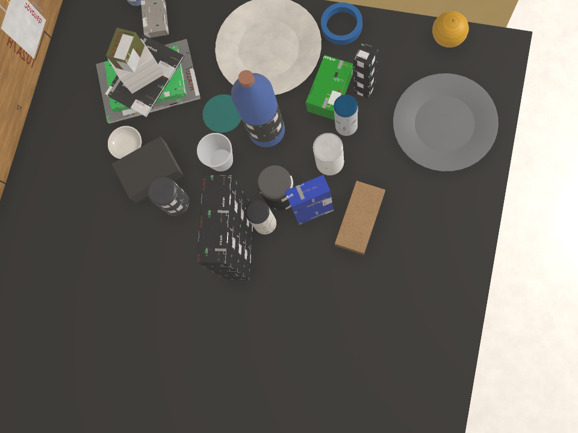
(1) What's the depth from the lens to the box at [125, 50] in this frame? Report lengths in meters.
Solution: Close to 1.46 m.
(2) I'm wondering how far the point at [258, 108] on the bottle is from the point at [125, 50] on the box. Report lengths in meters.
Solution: About 0.35 m.
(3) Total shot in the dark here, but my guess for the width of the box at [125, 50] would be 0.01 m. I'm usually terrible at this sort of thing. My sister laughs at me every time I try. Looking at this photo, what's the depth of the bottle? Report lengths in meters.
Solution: Roughly 1.36 m from the viewpoint.
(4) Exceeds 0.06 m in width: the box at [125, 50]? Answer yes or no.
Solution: yes
